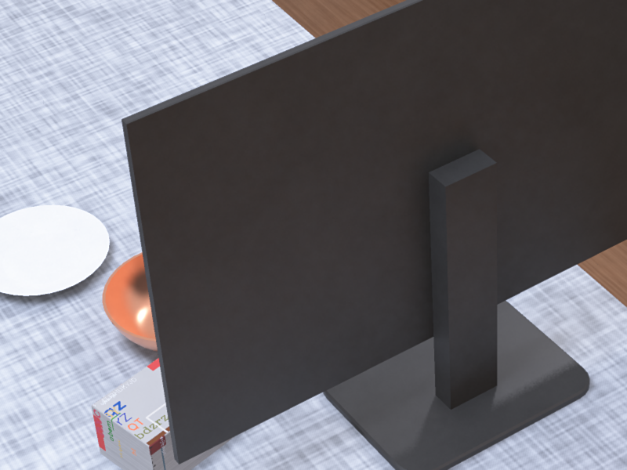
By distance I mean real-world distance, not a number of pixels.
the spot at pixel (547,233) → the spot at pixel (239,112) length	0.42 metres
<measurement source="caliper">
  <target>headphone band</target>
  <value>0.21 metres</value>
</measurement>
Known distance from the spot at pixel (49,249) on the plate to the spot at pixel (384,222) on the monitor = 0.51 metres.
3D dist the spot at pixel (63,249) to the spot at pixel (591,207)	0.57 metres
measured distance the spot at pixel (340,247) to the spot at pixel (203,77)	0.68 metres
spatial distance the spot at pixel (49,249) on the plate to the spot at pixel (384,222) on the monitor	0.51 metres
